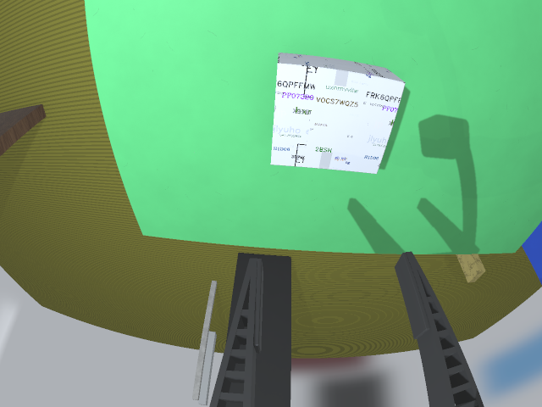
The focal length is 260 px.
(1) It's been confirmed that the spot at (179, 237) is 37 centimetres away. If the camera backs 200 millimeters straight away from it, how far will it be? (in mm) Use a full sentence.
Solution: Going by the figure you gave, it's 570 millimeters.
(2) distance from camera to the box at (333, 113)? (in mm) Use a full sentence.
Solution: The box at (333, 113) is at a depth of 187 millimeters.
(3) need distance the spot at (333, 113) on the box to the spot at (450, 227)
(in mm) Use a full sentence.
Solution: The 3D distance between the spot at (333, 113) on the box and the spot at (450, 227) comes to 290 millimeters.
